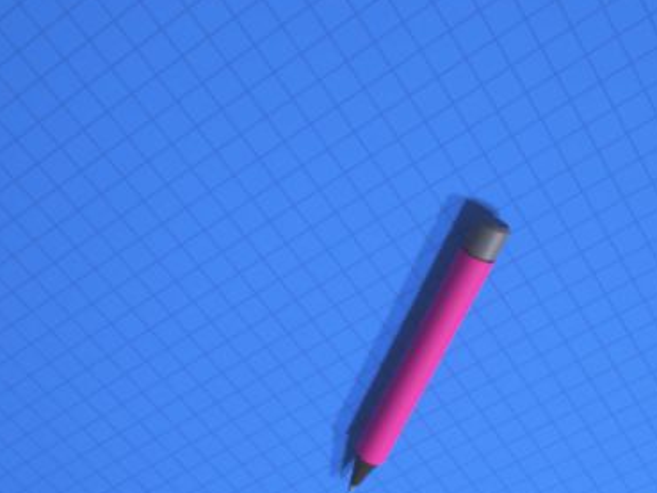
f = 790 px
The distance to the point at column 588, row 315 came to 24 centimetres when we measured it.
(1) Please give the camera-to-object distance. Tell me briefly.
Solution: It's 24 centimetres, as stated.
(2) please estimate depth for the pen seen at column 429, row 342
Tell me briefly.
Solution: It's 23 centimetres away.
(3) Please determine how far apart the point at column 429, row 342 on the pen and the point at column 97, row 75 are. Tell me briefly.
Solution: I get 11.8 centimetres.
